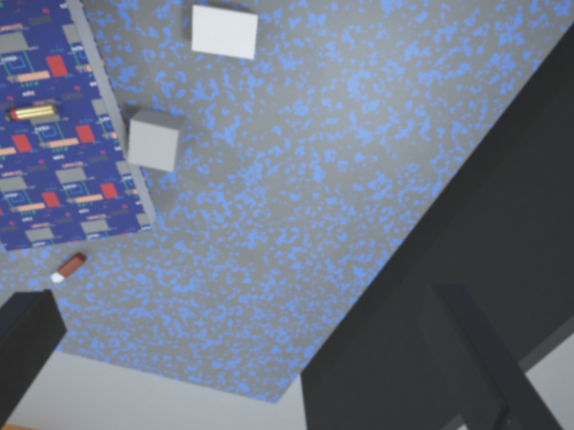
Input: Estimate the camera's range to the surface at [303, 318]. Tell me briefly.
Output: The surface at [303, 318] sits about 56.2 cm away.
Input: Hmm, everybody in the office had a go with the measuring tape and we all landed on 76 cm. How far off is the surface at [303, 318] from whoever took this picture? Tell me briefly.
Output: It's 76 cm away.
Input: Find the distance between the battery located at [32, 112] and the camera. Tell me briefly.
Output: 46.4 cm from the camera.
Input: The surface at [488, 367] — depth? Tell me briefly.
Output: The depth is 9 cm.
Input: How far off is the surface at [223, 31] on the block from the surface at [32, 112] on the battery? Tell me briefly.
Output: It comes to 26 cm.
